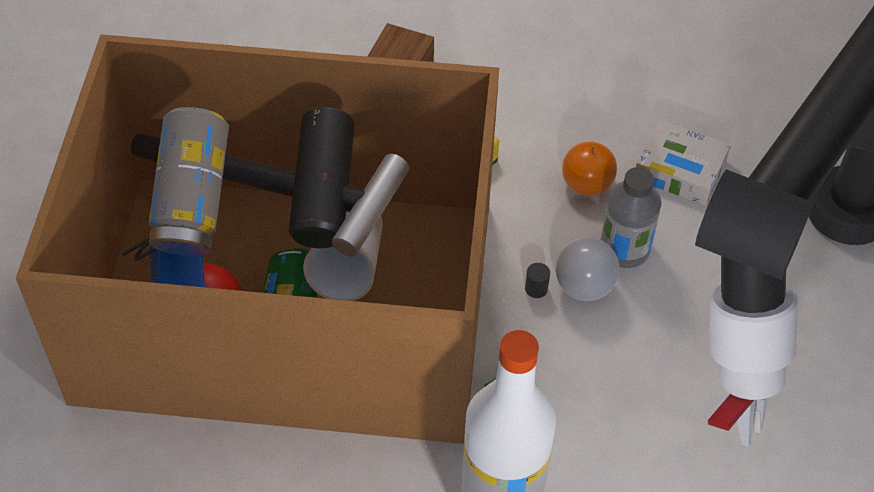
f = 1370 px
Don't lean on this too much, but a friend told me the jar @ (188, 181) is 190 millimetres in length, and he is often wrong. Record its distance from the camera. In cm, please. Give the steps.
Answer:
Actual span ≈ 13.9 cm
Endpoints: (178, 254), (198, 108)
Apparent span = √((198 − 178)² + (254 − 108)²) = 147 px
Distance = focal length × actual span / apparent span = 1370 × 13.9 / 147 = 129.5 cm
